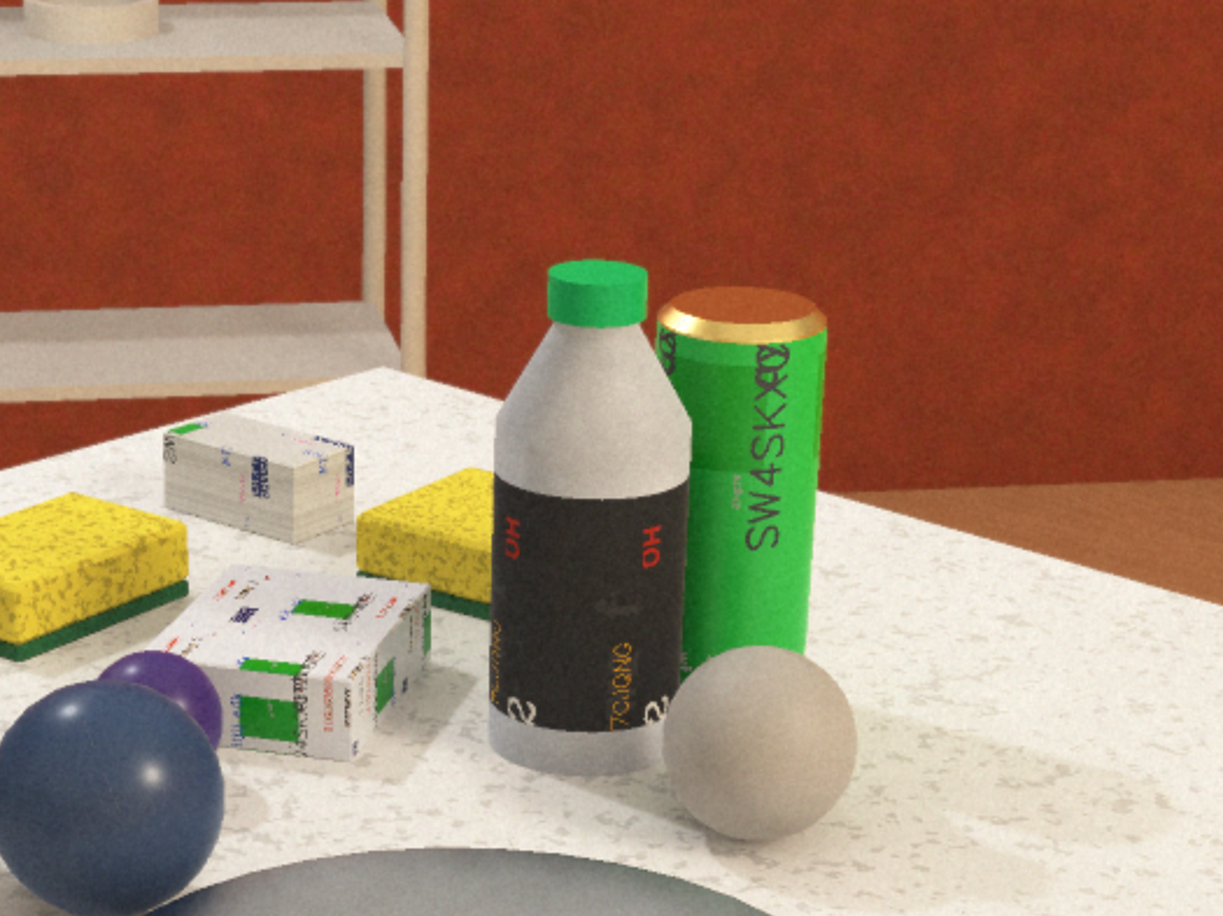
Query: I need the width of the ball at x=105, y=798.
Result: 65 mm
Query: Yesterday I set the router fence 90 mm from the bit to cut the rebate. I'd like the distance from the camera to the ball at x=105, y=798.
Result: 861 mm
